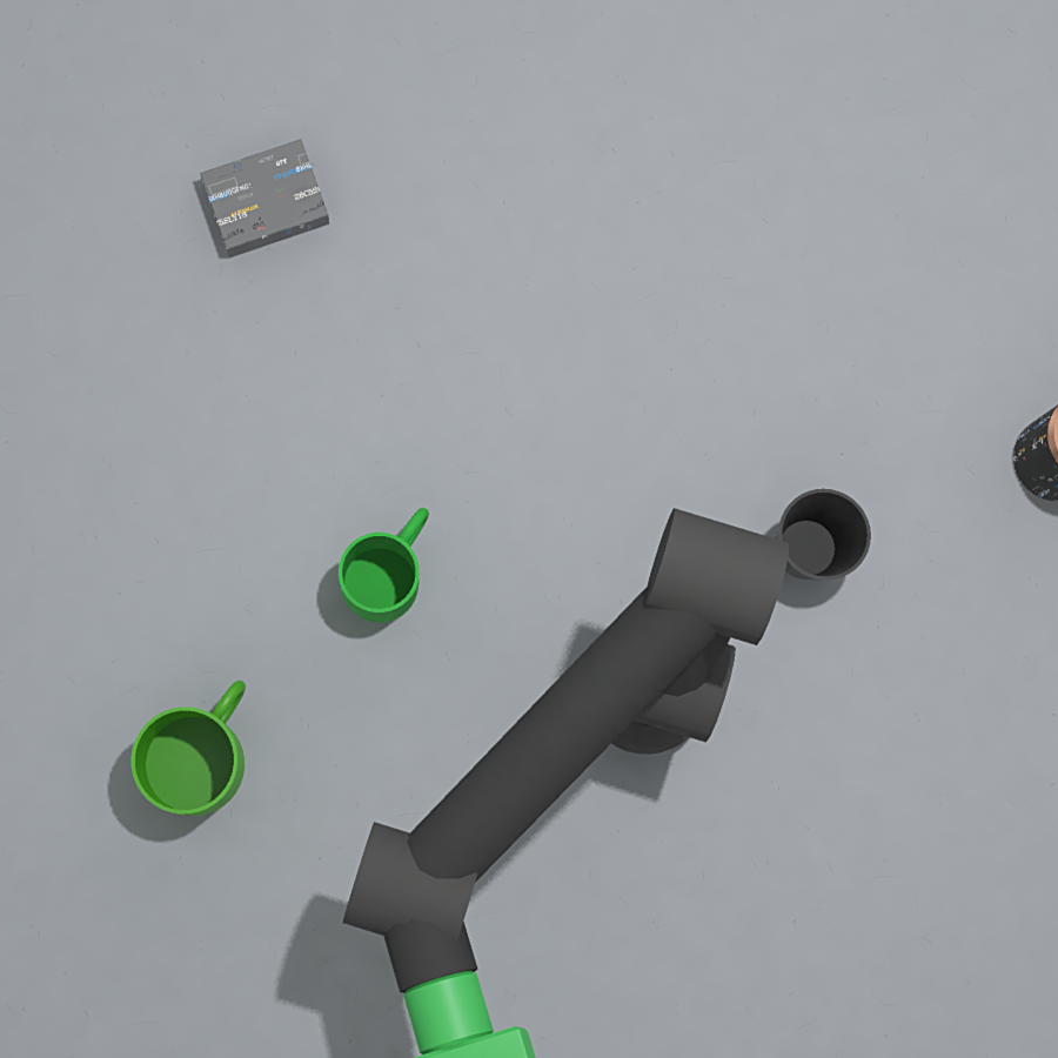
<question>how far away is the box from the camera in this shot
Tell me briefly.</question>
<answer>The depth of the box is 189 cm.</answer>
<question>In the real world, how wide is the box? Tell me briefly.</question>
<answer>The width across the box works out to 9 cm.</answer>
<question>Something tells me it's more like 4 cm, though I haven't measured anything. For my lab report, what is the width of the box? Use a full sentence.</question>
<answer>The physical width of the box comes out to 9 cm.</answer>
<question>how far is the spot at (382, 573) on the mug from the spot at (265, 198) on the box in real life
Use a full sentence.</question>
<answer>A straight line from the spot at (265, 198) on the box to the spot at (382, 573) on the mug would be 34 cm long.</answer>
